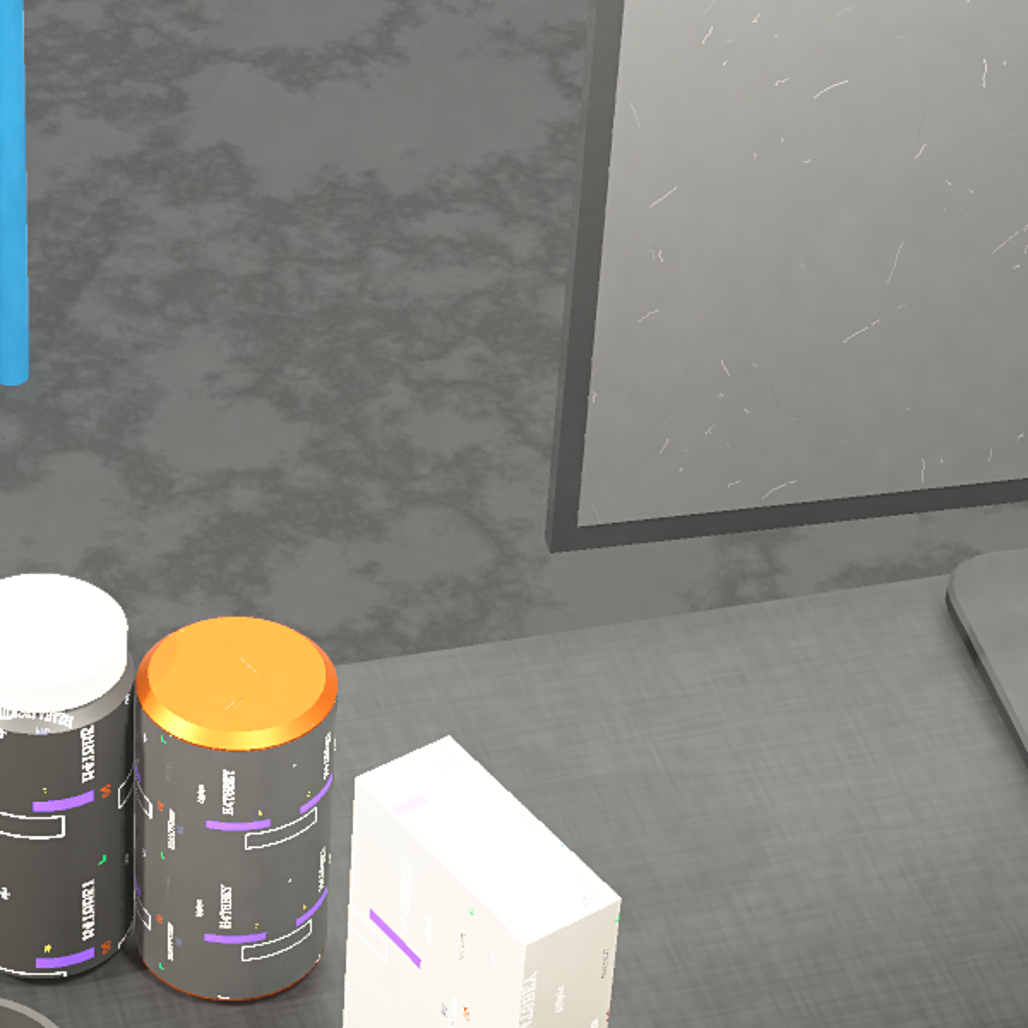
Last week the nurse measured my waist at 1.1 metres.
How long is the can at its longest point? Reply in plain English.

The overall length of the can works out to 0.13 metres.

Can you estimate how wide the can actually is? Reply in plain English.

The true width of the can is 0.06 metres.

